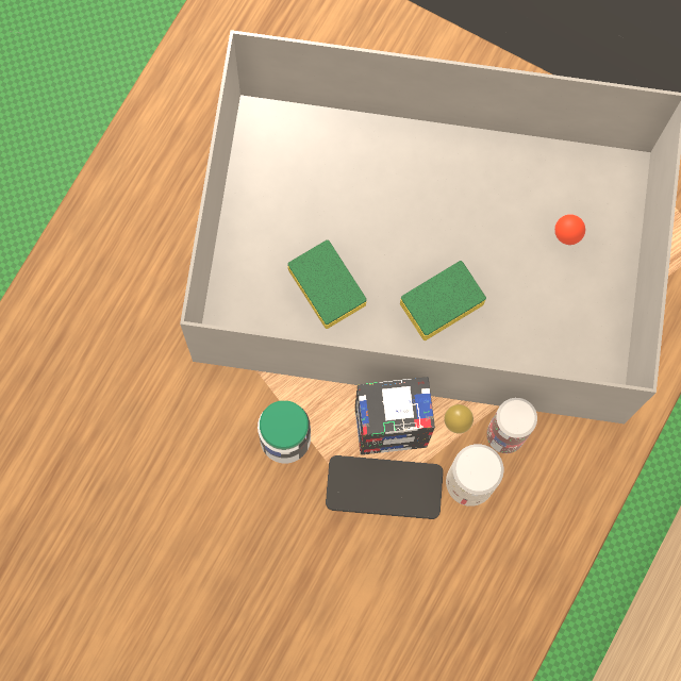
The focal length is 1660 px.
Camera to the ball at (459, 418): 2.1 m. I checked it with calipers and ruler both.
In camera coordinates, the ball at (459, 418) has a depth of 2.1 m.
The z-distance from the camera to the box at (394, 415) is 1.99 m.
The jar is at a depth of 2.02 m.
